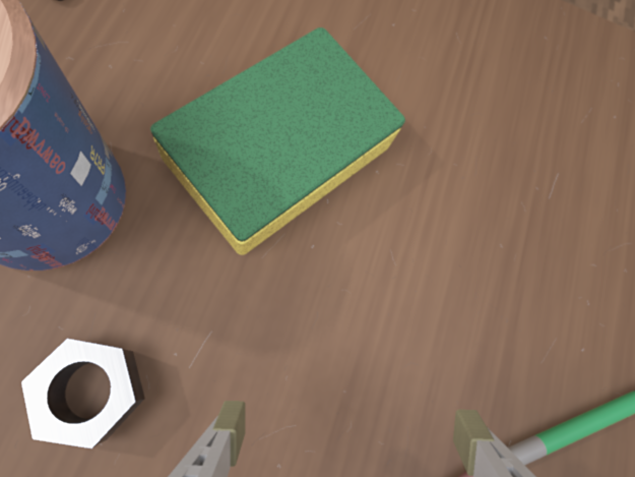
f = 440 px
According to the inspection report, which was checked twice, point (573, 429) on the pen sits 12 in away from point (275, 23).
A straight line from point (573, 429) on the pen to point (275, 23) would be 12 in long.
